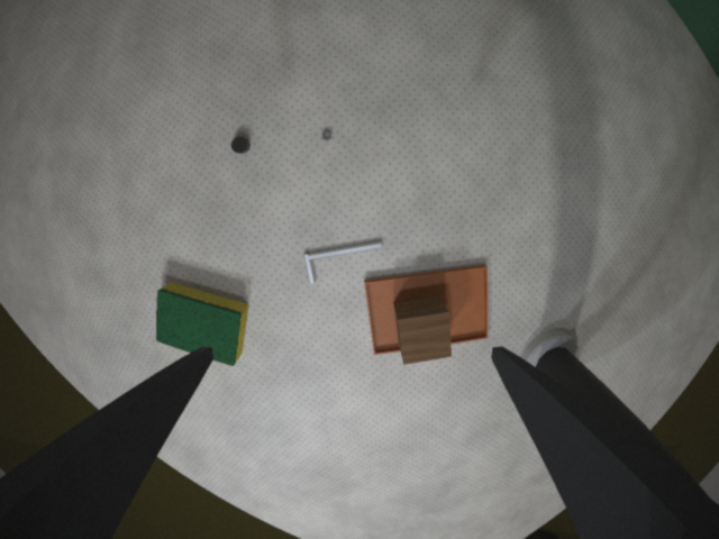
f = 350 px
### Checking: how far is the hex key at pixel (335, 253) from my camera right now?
37.7 cm

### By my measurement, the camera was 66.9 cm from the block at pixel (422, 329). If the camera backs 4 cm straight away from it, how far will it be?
70.9 cm

